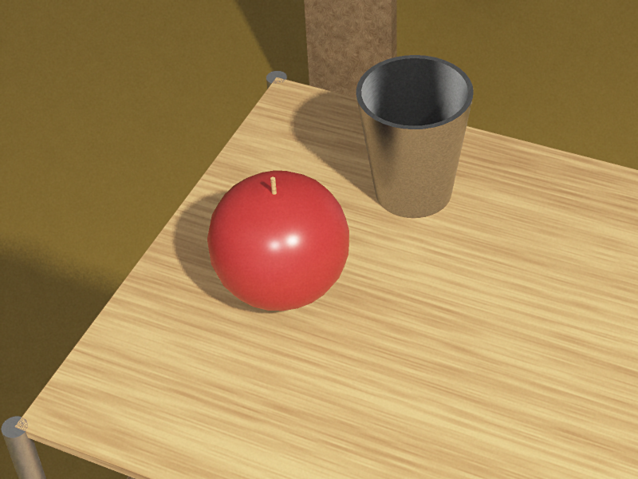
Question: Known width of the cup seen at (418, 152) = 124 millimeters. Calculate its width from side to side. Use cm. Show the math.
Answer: Real span ~ 12.4 cm (given)
So the width is 12.4 cm.
